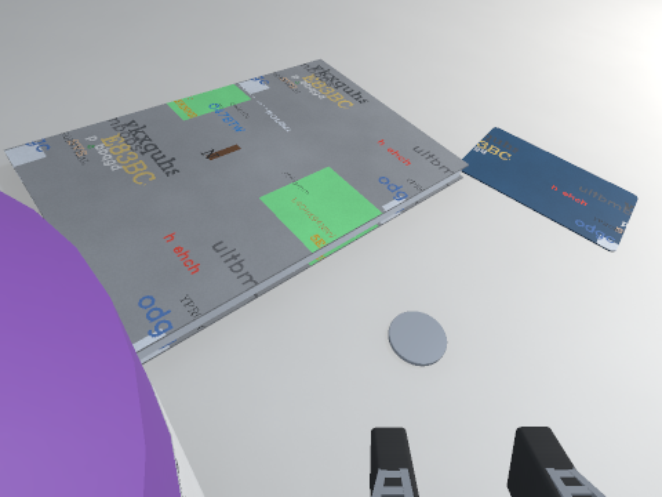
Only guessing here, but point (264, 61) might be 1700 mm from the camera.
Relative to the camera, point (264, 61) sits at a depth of 279 mm.
